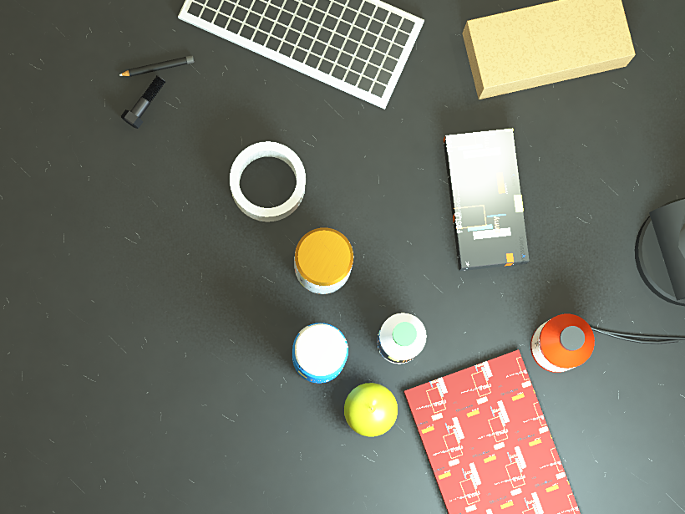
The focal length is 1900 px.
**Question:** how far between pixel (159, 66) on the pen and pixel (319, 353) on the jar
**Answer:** around 0.46m

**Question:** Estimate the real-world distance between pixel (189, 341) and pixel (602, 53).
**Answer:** around 0.65m

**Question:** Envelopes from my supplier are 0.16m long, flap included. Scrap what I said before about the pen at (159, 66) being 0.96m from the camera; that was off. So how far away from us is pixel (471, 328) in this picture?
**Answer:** around 2.49m

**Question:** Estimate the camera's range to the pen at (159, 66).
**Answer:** around 2.51m

